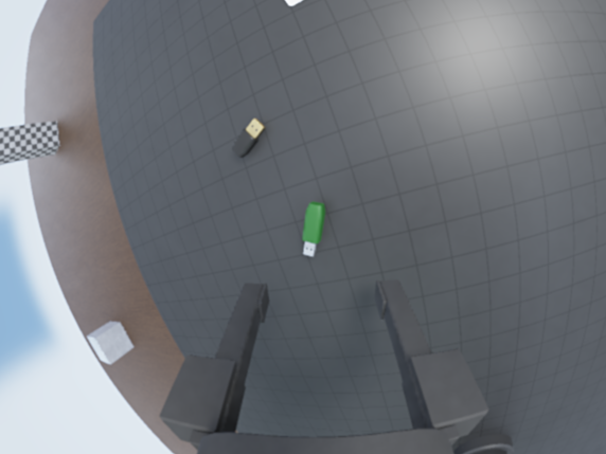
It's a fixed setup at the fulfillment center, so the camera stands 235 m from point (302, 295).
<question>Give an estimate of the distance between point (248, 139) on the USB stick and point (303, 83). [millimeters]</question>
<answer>63 mm</answer>
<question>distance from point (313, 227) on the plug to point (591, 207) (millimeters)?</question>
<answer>239 mm</answer>
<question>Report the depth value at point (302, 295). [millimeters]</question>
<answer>I think there's been a mix-up: it looks like 235 mm, not 235 m.</answer>
